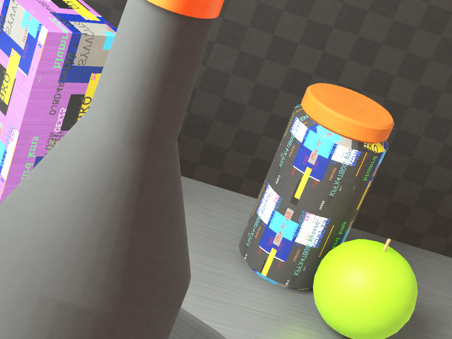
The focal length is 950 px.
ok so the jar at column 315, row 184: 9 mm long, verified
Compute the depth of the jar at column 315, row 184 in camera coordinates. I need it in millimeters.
Approximately 701 mm.
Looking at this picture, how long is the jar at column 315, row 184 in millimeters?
That 9 mm doesn't fit this picture. I'd estimate 161 mm.
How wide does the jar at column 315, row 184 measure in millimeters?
Around 75 mm, I'd say.
